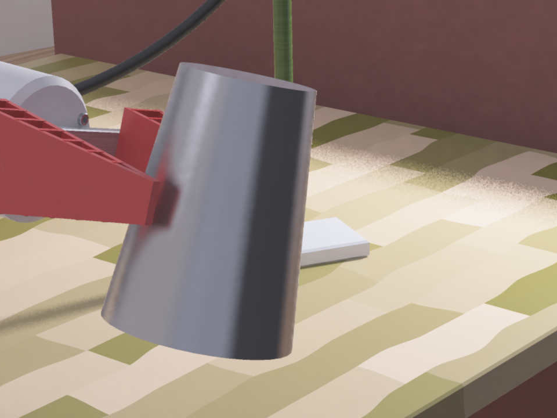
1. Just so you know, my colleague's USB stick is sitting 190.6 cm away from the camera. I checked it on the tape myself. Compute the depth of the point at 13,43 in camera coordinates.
505.6 cm
